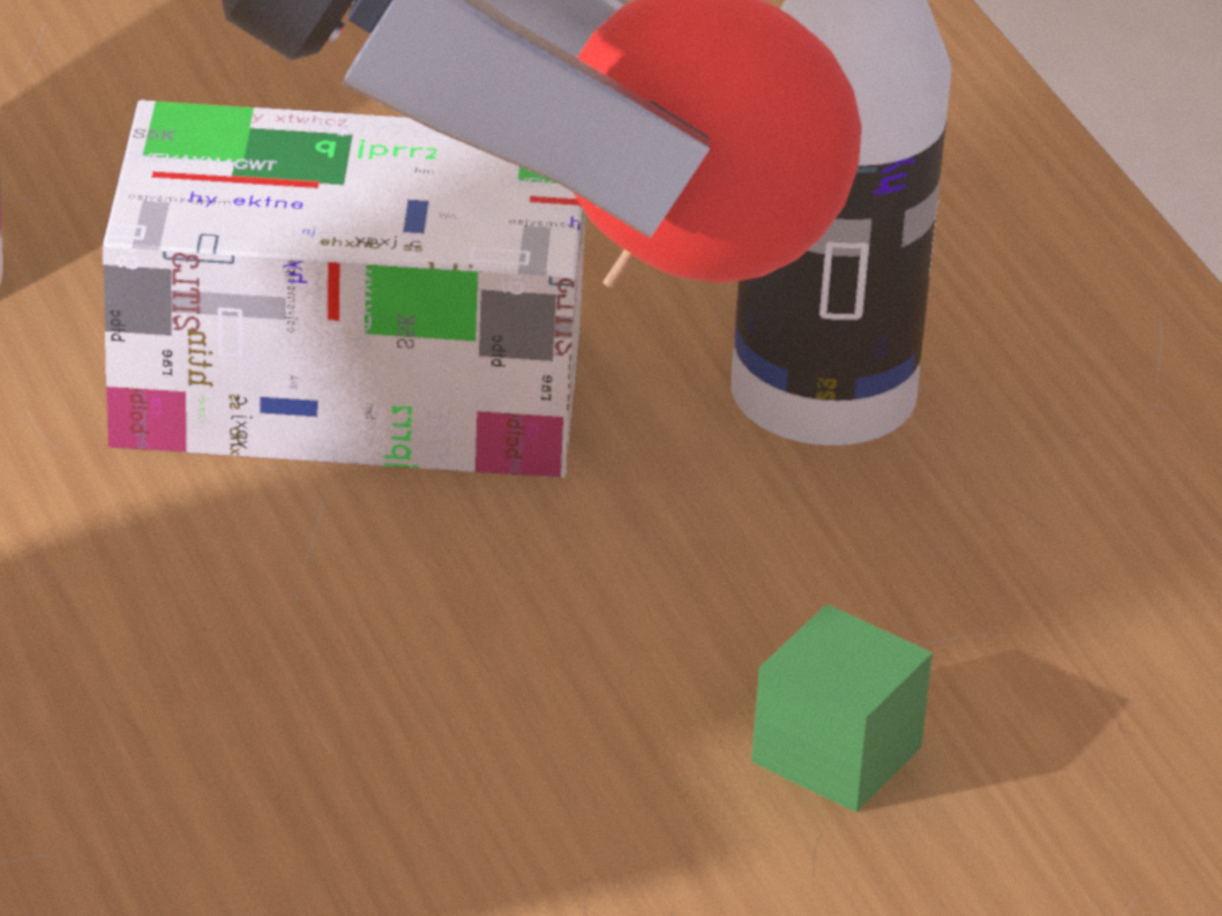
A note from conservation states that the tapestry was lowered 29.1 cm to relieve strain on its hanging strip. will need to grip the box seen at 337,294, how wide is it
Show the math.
Distance: about 120.1 cm
Endpoints: (104, 272), (580, 304)
Apparent span = sqrt((580 - 104)^2 + (304 - 272)^2) = 477 px
Focal length: about 4620 px
Real span = distance * apparent span / focal length = 120.1 * 477 / 4620 = 12.4 cm
